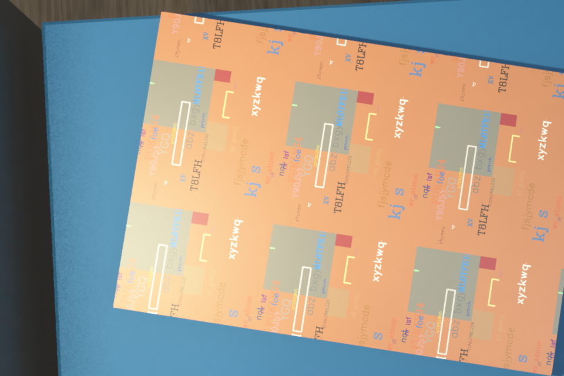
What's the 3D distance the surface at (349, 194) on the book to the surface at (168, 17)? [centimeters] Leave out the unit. 12.7
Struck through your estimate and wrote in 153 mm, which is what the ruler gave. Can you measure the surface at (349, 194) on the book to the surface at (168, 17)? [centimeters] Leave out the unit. 15.3
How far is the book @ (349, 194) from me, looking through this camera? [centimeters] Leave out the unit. 64.4
